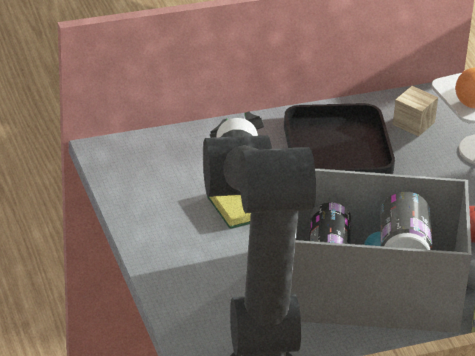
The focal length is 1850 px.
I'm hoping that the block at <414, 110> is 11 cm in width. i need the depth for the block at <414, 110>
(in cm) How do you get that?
True span ≈ 8.5 cm
Endpoints: (395, 102), (434, 119)
Span in the image = √((434 − 395)² + (119 − 102)²) = 43 px
Depth = focal length × true span ÷ span in the image = 1850 × 8.5 ÷ 43 = 365.7 cm
